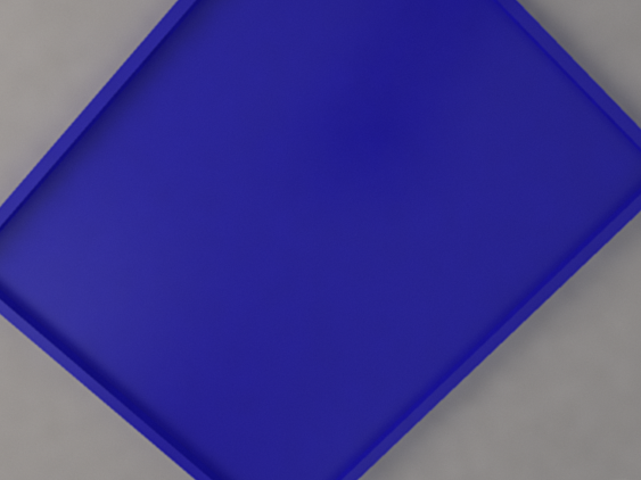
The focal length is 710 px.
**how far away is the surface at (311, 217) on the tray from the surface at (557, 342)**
144 mm

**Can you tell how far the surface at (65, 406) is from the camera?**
390 mm

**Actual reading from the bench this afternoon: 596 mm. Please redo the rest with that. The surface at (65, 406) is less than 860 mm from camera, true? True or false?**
true

